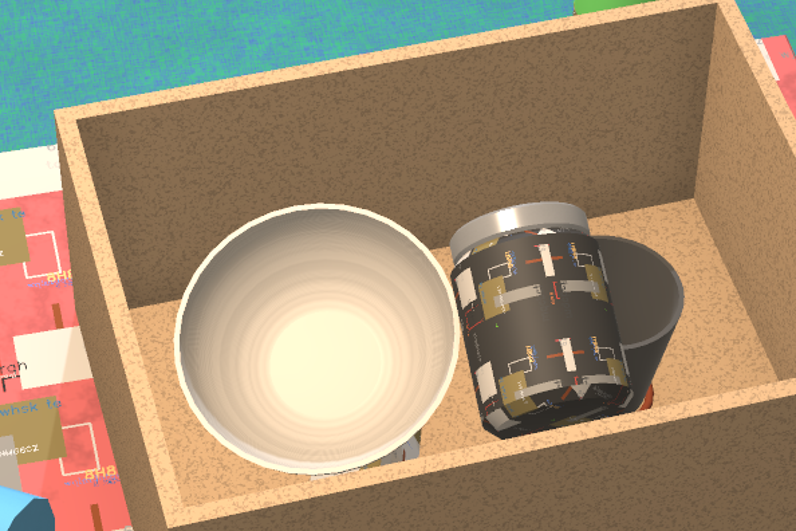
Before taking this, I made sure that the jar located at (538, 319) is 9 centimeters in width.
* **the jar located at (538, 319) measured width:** 9 centimeters.
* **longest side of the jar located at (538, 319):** 13 centimeters.
